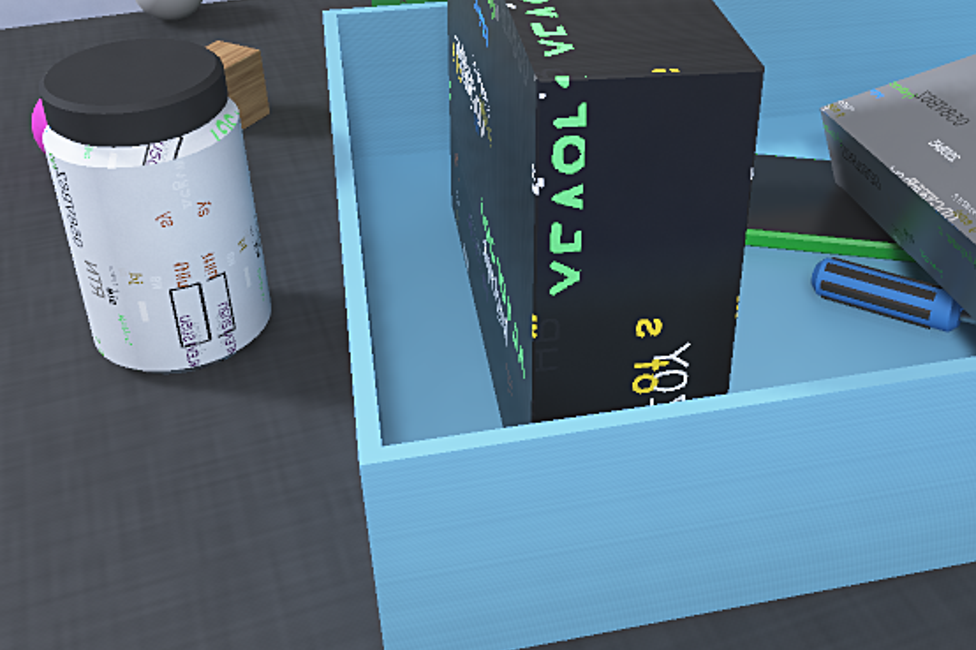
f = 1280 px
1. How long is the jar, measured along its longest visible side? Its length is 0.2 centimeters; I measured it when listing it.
That 0.2 centimeters doesn't fit this picture. I'd estimate 11.7 centimeters.
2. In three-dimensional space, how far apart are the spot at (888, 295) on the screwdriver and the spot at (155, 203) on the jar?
26.2 centimeters.
